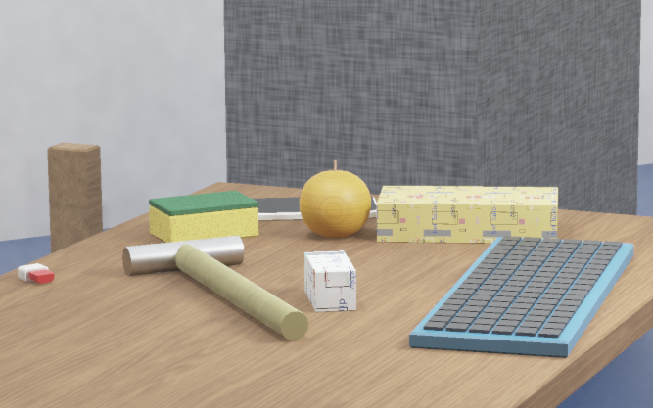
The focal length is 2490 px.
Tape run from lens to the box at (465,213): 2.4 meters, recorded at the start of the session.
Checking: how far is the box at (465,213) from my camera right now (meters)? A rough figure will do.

2.4 meters

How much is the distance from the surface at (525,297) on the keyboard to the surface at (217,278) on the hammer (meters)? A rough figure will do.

0.3 meters

